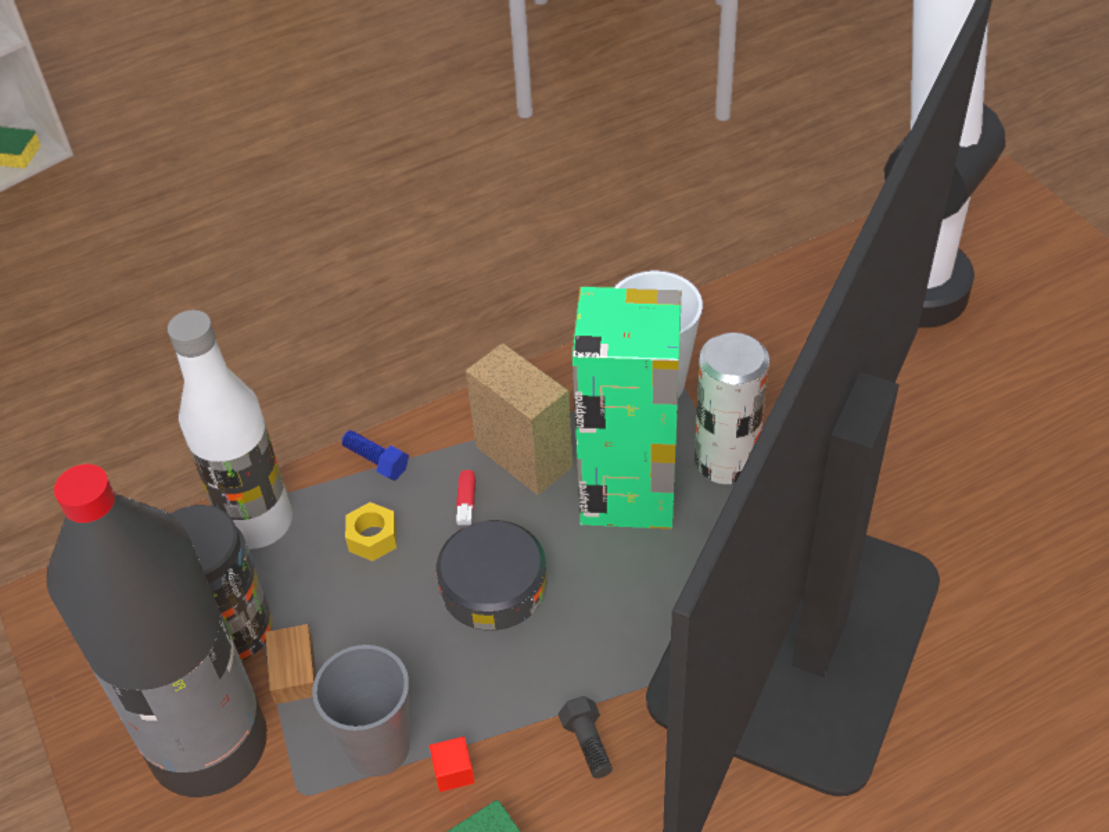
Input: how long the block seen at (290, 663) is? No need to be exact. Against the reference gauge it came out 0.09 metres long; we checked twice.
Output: 0.09 metres
